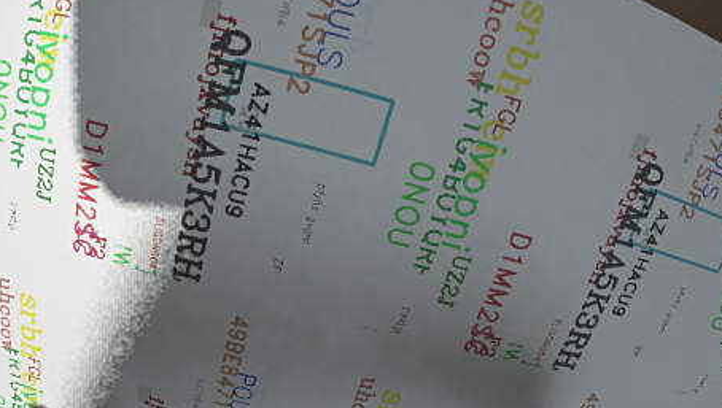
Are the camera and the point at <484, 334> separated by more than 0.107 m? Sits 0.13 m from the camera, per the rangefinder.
Yes.

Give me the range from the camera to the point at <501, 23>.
0.107 m.

